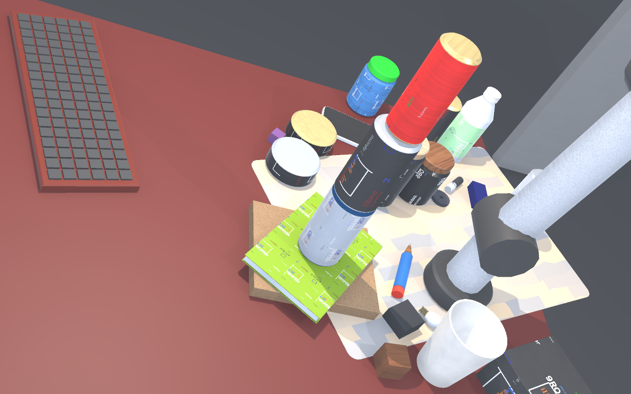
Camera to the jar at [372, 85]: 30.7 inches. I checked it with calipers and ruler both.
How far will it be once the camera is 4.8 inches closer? 25.9 inches
